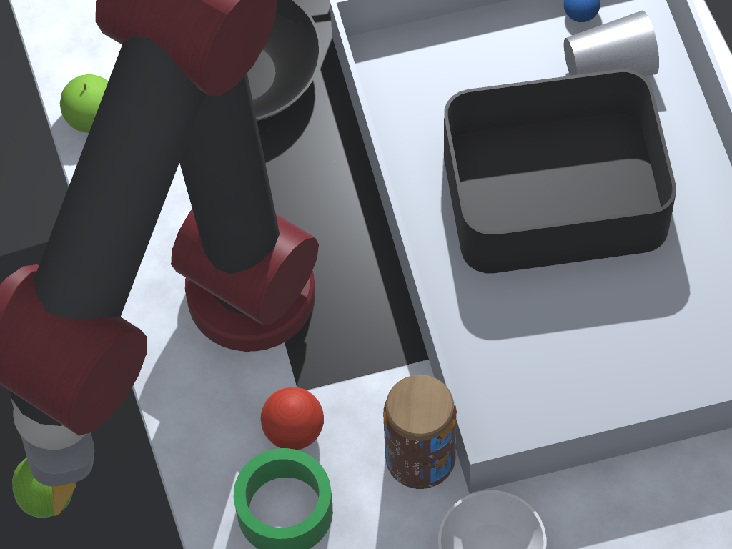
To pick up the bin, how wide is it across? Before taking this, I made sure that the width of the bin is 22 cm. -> 22 cm
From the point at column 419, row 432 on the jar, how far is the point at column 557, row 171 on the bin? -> ~39 cm
